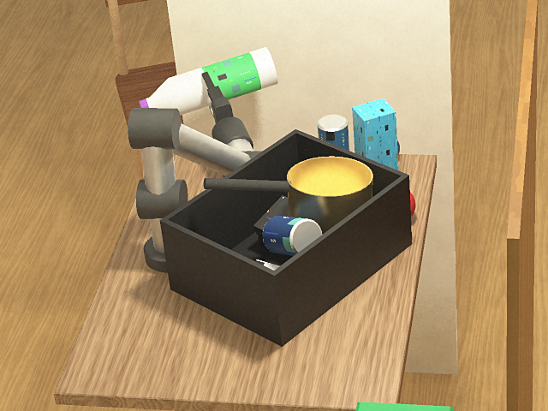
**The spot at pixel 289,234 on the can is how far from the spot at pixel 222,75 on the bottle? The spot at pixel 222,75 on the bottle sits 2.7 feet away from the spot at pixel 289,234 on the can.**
2.7 feet

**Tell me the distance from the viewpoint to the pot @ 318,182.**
around 13.3 feet

